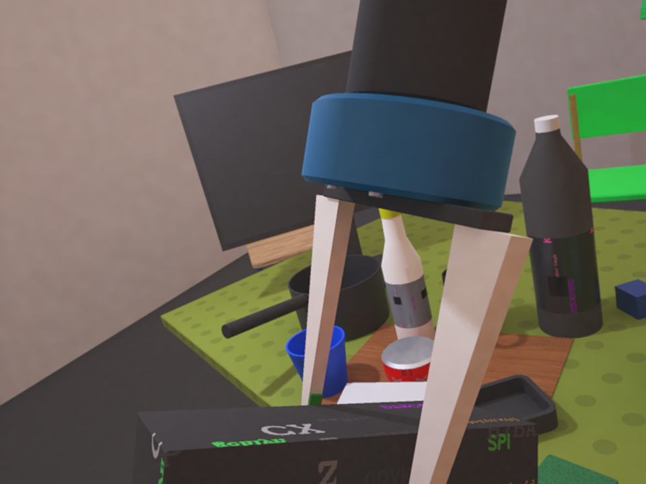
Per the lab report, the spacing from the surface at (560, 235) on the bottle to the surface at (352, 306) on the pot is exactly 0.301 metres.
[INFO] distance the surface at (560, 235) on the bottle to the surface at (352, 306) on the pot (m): 0.301
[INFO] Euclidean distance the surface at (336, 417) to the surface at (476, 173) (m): 0.107
